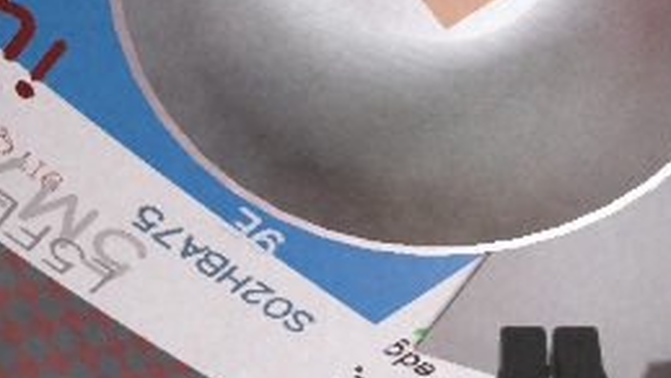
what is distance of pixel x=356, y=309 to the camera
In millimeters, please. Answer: about 323 mm
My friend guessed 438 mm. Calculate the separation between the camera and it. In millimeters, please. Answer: about 323 mm
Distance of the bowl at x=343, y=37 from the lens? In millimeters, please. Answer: about 240 mm
